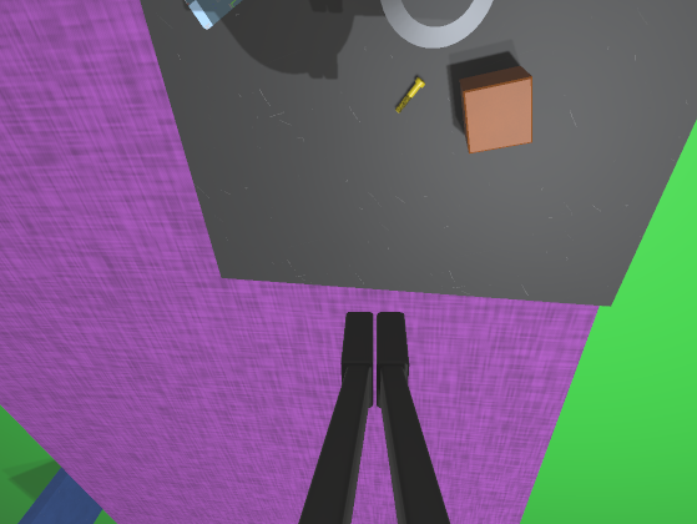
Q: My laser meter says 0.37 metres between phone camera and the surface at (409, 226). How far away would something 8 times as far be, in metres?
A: That would be 2.96 metres.
